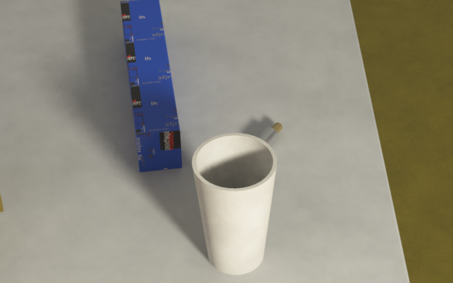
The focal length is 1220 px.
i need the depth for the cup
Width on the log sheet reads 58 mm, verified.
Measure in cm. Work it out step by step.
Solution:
Physical size = 5.8 cm (as stated)
Edges: (198, 198), (270, 208)
Size in pixels = √((270 − 198)² + (208 − 198)²) = 73 px
Distance from the camera = focal length × physical size ÷ size in pixels = 1220 × 5.8 ÷ 73 = 96.9 cm
